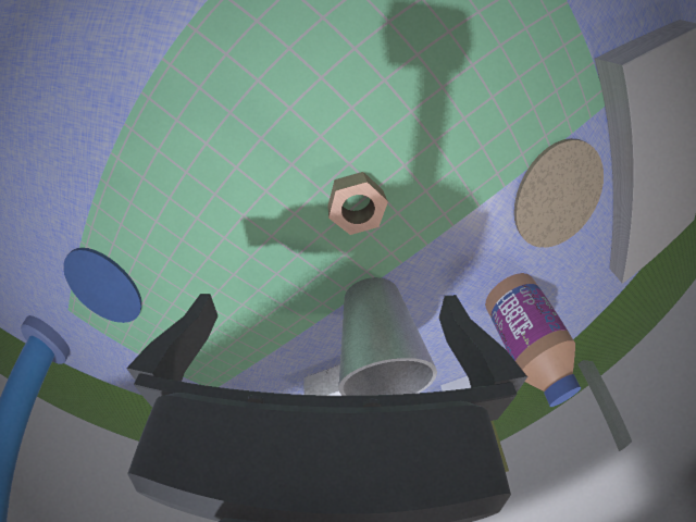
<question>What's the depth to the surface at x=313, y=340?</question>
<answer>0.281 m.</answer>
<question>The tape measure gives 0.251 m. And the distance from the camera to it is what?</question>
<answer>0.251 m.</answer>
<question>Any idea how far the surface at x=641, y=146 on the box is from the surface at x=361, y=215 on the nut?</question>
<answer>0.211 m.</answer>
